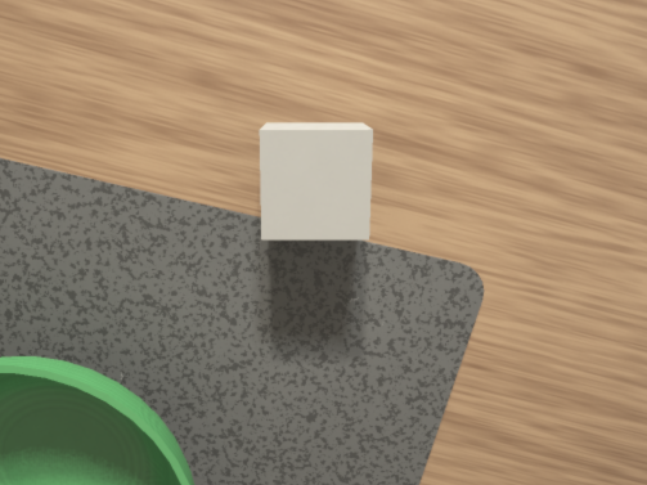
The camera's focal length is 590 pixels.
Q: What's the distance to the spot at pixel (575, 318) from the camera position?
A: about 25.1 cm
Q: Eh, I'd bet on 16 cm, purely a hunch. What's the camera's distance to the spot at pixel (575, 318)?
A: about 25.1 cm
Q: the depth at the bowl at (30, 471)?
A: about 25.6 cm
